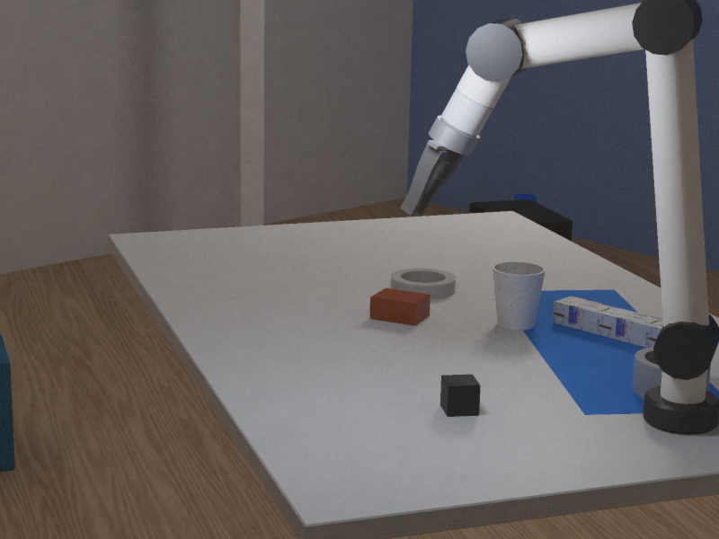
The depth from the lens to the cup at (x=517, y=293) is 2.16 meters.
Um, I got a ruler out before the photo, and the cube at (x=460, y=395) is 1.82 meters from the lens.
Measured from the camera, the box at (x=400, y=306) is 2.2 meters away.
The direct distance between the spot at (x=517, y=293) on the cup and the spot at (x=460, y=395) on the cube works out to 0.38 meters.
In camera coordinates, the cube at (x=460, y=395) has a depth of 1.82 meters.
